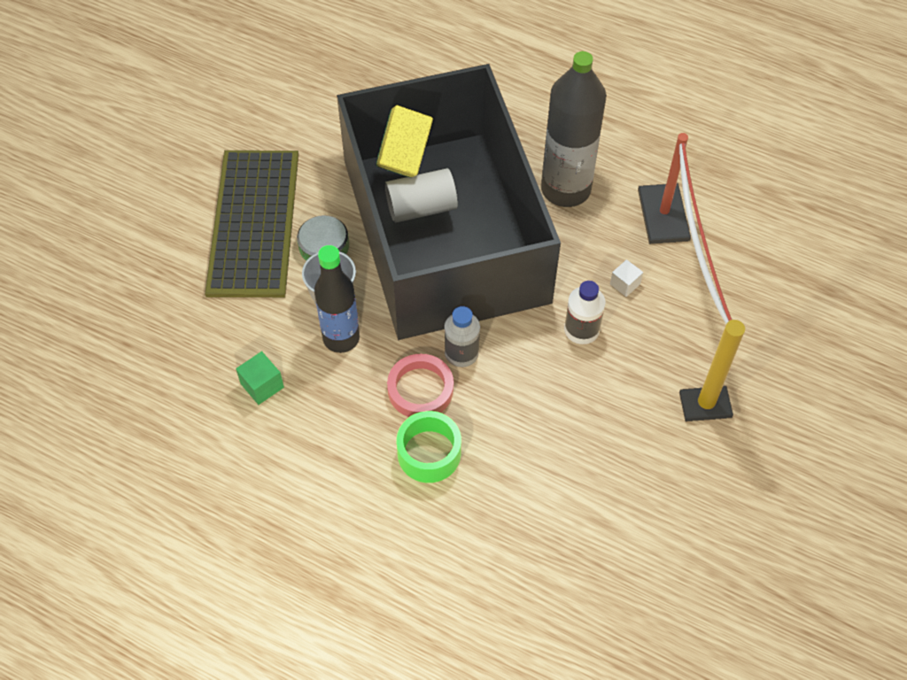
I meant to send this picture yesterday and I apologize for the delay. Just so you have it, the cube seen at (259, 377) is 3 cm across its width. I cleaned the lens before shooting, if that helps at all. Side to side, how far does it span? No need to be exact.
3 cm
